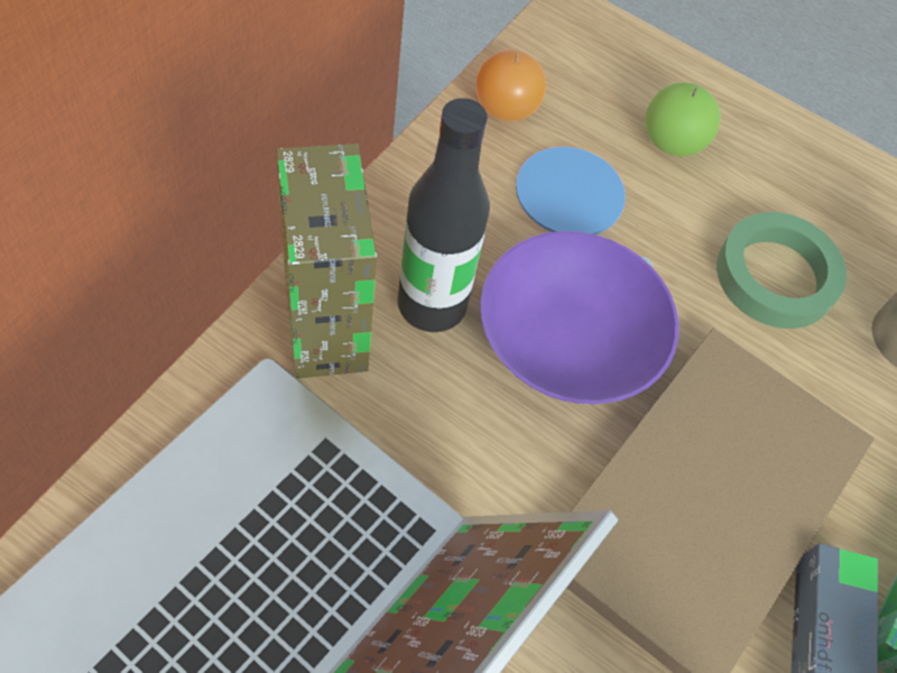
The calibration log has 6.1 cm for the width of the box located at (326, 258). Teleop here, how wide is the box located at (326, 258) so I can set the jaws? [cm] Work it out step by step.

Actual size ≈ 6.1 cm (as stated)
So the width is 6.1 cm.
